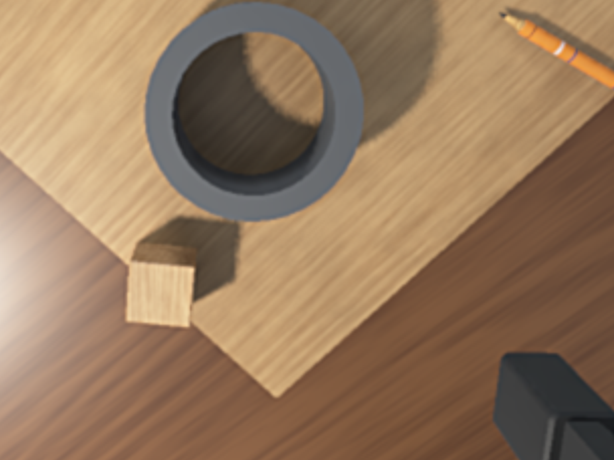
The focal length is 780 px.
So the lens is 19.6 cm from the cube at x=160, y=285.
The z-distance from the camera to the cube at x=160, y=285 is 19.6 cm.
